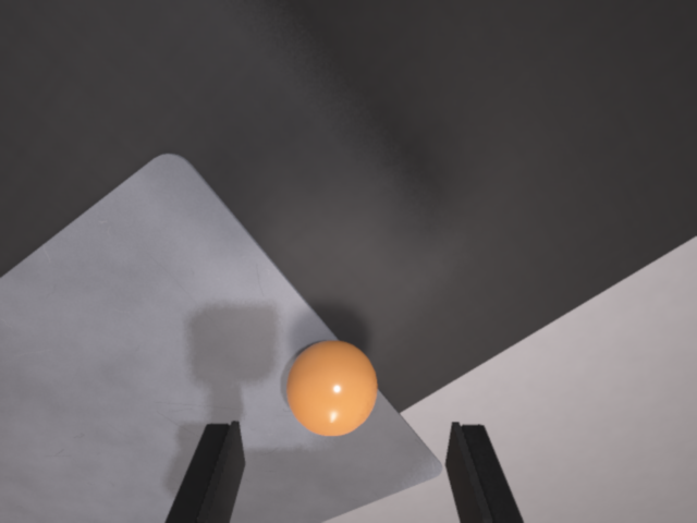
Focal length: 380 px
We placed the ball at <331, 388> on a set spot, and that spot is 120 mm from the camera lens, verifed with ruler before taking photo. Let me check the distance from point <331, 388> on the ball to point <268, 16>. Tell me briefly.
108 mm

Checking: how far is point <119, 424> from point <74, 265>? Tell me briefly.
I get 80 mm.

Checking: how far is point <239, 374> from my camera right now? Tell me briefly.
It's 154 mm away.

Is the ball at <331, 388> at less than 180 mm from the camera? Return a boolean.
true

